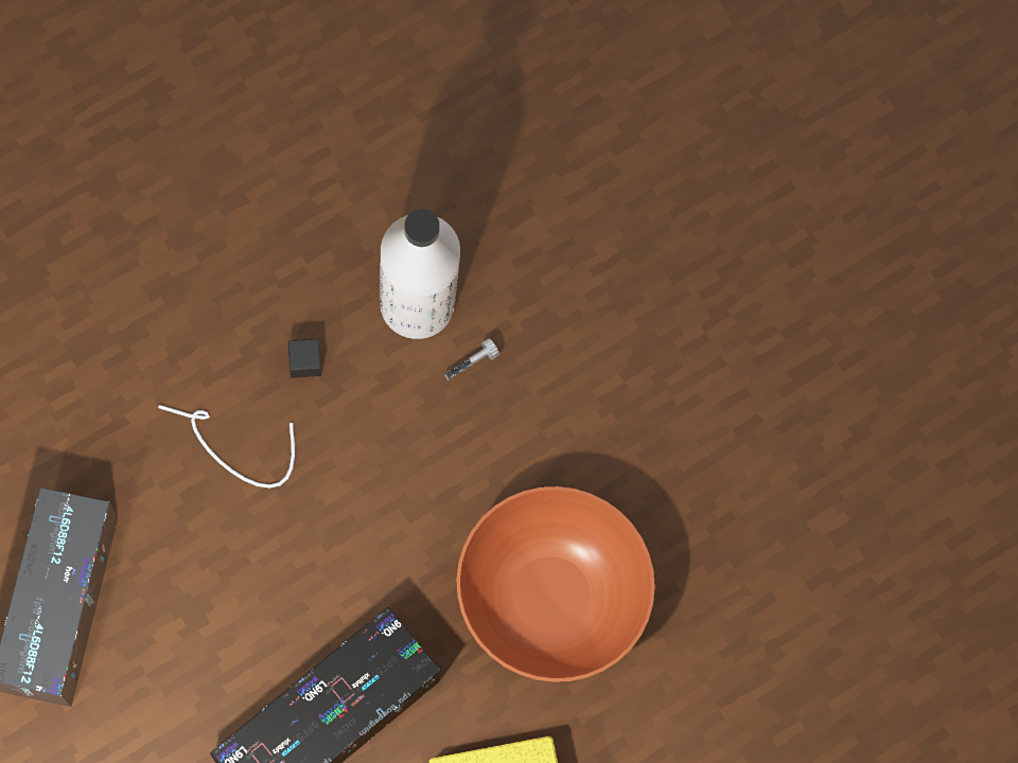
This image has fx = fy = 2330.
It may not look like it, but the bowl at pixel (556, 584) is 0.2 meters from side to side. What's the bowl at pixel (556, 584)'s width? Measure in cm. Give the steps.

Actual span = 20.0 cm, as given
There's nothing to calculate: the width is 20.0 cm.
